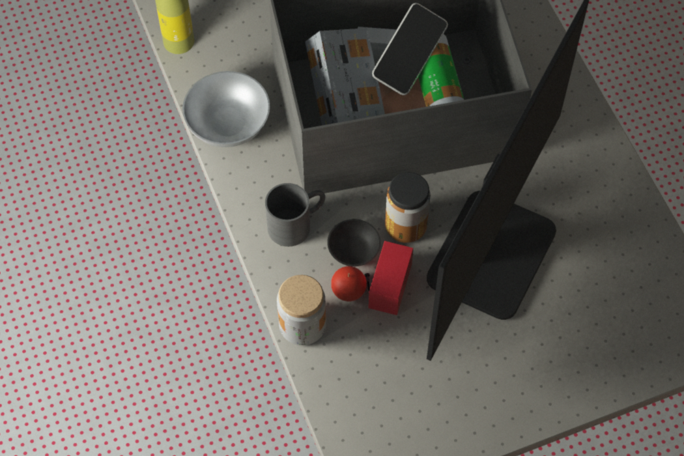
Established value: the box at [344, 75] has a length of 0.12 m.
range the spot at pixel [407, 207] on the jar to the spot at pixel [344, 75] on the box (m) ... 0.19
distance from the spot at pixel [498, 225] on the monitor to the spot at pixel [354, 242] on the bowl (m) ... 0.21
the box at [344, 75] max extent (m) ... 0.12
